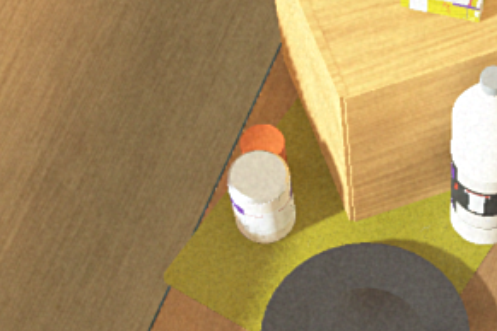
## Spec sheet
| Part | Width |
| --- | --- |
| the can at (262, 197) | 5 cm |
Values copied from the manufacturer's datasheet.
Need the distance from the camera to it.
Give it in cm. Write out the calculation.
Physical size = 5.0 cm (from the question)
Opposite edges: (233, 202), (290, 190)
Apparent size = √((290 - 233)² + (202 - 190)²) = 58 px
Focal length ≈ 1710 px
Depth = focal length × physical size / apparent size = 1710 × 5.0 / 58 = 147.4 cm
